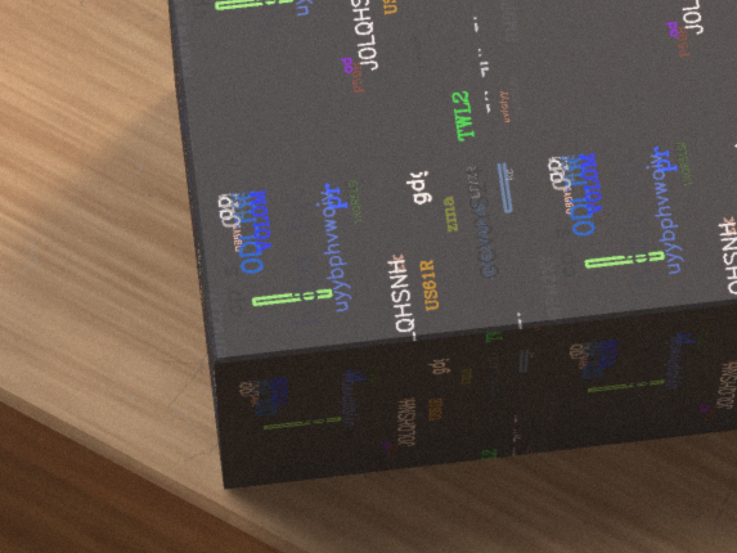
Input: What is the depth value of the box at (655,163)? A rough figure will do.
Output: 100 cm
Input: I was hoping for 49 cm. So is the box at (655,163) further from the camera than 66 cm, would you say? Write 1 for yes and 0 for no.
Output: 1
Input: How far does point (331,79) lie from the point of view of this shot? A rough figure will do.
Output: 101 cm
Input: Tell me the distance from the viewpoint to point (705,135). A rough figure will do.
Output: 100 cm
